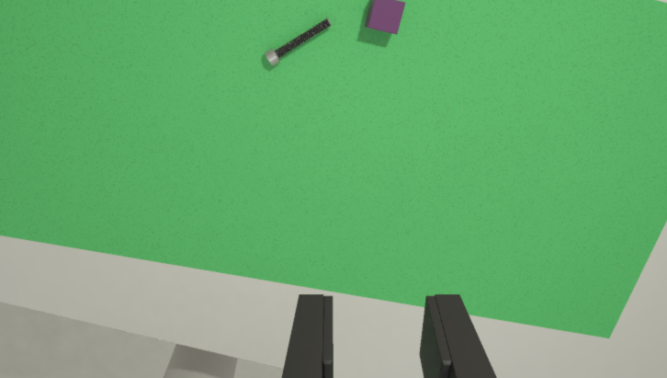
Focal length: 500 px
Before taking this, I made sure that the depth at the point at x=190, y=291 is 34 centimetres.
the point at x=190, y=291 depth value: 34 centimetres.
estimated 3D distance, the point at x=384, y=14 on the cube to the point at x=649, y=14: 15.7 centimetres.
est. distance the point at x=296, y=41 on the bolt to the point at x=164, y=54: 7.6 centimetres.
